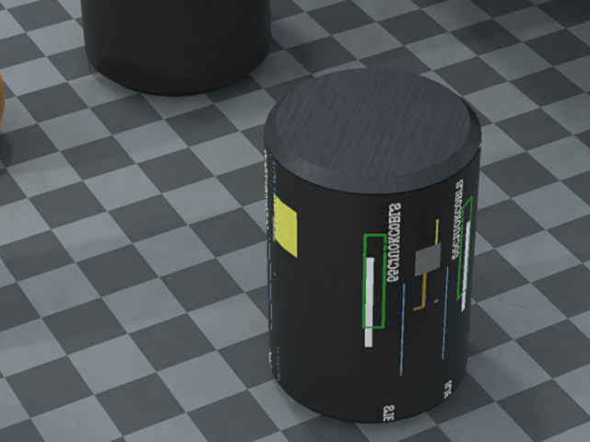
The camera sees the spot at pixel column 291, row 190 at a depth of 598 millimeters.
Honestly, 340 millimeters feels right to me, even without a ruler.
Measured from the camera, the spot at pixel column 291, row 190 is 598 millimeters away.
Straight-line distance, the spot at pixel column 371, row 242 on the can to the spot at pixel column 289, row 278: 40 millimeters.
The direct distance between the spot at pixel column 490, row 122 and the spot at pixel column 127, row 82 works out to 165 millimeters.
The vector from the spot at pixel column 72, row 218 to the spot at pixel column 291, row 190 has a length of 179 millimeters.
